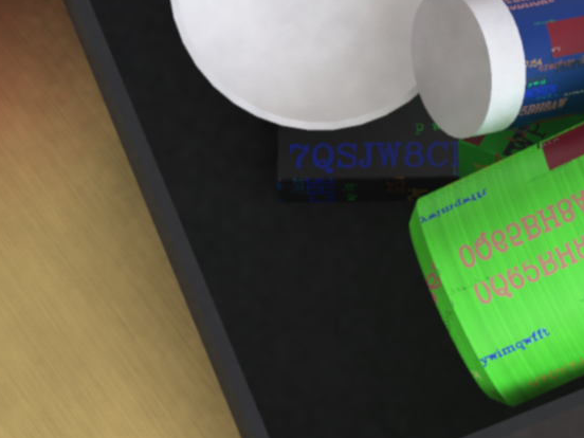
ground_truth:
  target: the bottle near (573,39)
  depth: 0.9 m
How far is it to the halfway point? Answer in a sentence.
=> That would be 0.45 m.
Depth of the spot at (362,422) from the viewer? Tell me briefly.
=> Depth: 1.03 m.
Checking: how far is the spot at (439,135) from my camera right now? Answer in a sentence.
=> The camera is 1.04 m from the spot at (439,135).
